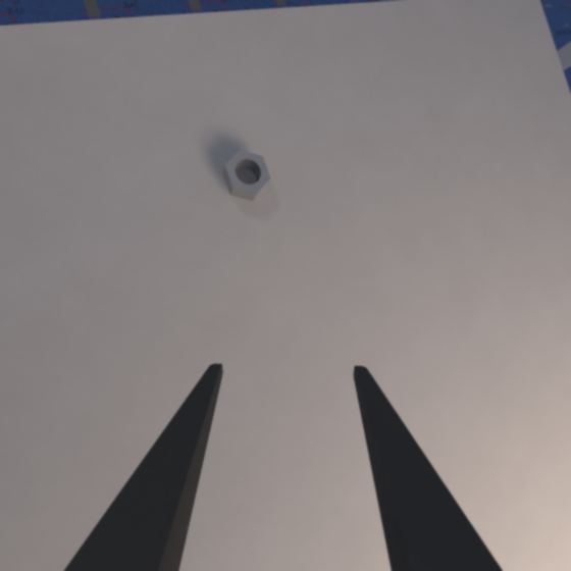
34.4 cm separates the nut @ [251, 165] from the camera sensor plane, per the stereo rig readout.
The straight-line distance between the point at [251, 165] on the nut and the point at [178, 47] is 14.4 cm.
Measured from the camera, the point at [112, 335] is 30.1 cm away.
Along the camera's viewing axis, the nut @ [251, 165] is 34.4 cm out.
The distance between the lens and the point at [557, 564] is 43.4 cm.
